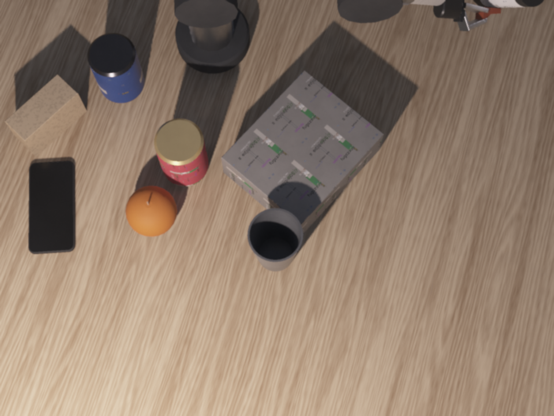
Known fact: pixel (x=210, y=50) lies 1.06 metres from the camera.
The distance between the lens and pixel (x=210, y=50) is 1.06 metres.
